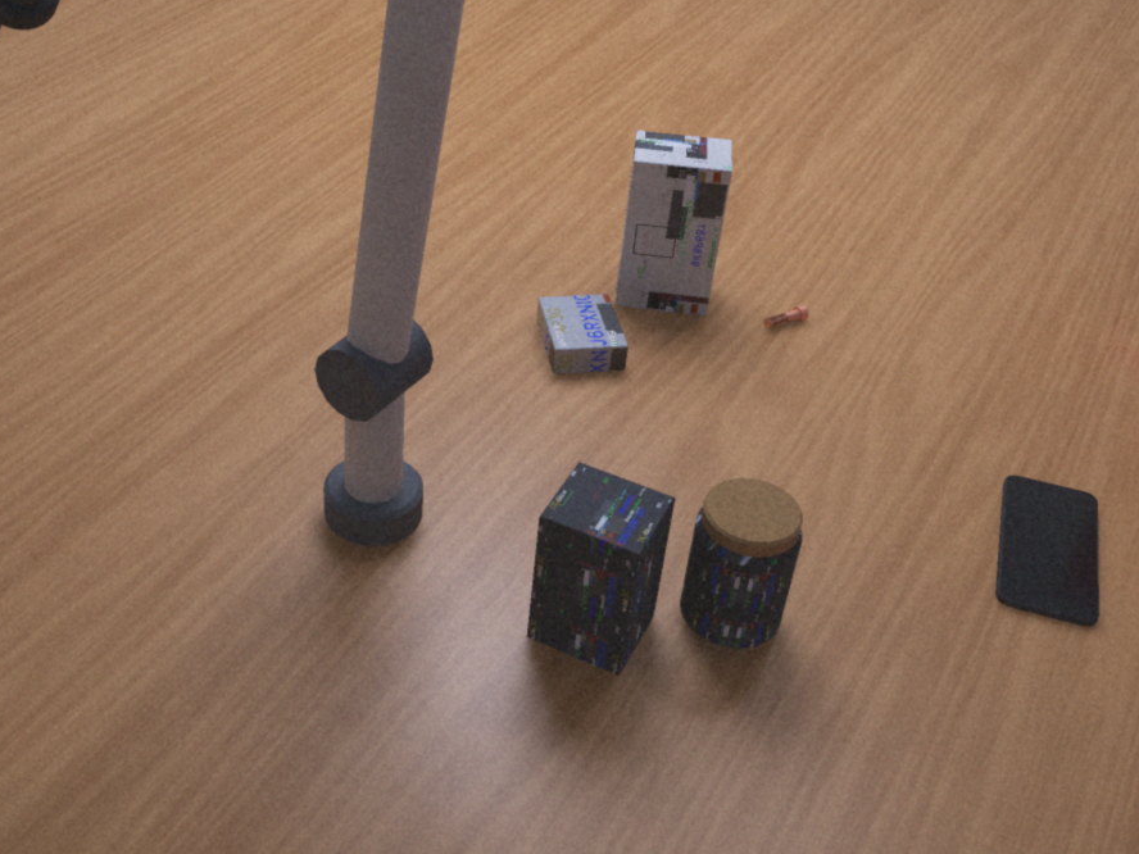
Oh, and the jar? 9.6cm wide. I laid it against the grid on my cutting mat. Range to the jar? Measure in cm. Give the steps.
Actual span = 9.6 cm, as given
Endpoints: (690, 550), (792, 575)
Apparent span = √((792 − 690)² + (575 − 550)²) = 105 px
Focal length ≈ 1450 px
Distance from the camera = focal length × actual span / apparent span = 1450 × 9.6 / 105 = 132.6 cm
